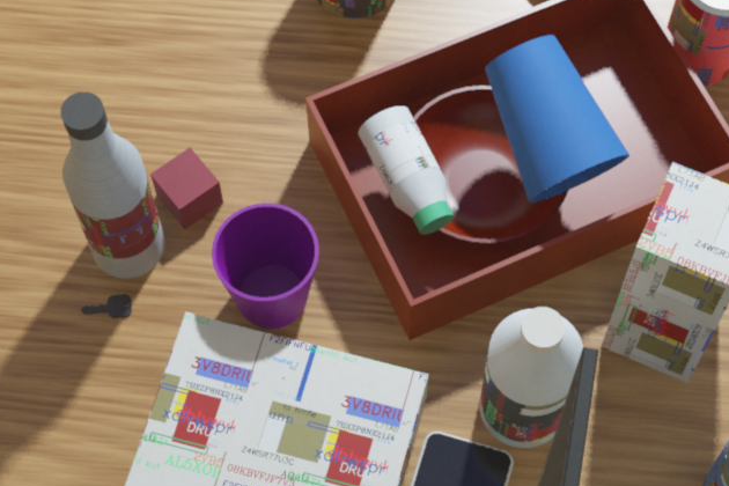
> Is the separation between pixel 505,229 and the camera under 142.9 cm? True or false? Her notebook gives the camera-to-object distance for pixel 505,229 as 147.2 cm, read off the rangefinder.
False
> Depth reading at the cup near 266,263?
146.9 cm
